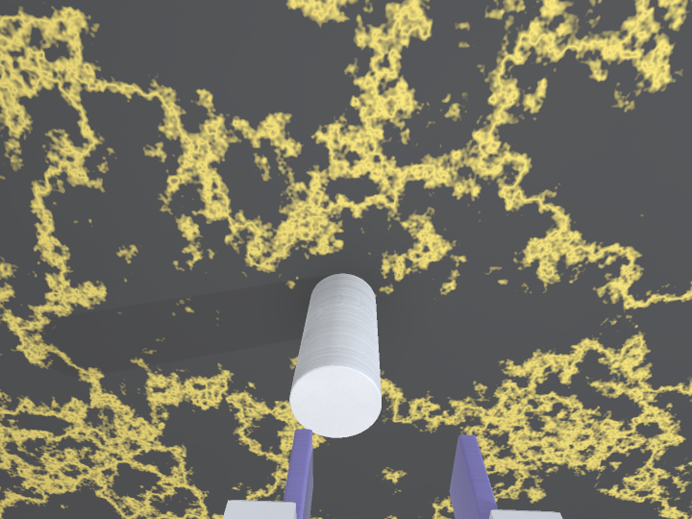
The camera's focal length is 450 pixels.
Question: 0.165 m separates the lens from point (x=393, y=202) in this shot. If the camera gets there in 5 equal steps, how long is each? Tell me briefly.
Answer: It works out to 0.033 m.

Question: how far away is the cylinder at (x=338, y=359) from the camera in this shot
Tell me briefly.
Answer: It's 0.126 m away.

